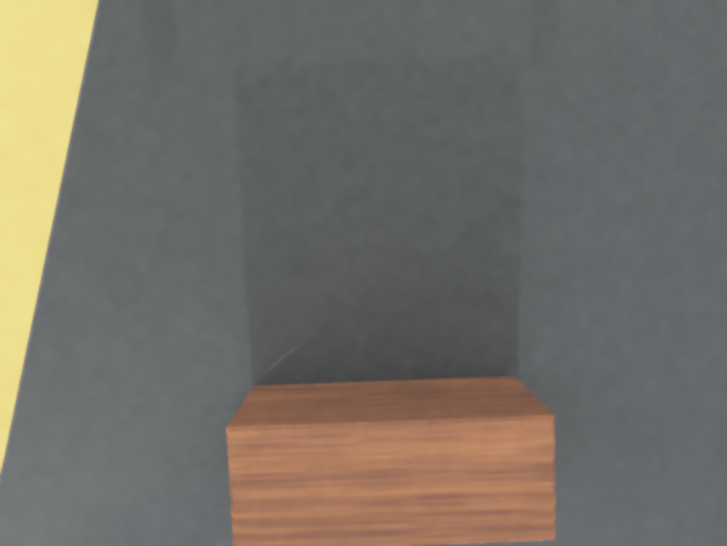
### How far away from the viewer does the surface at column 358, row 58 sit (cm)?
18.4

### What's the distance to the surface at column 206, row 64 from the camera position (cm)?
18.4

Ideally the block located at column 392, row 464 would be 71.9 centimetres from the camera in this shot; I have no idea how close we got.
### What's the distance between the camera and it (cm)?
15.2

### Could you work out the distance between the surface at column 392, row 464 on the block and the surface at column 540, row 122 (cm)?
11.6

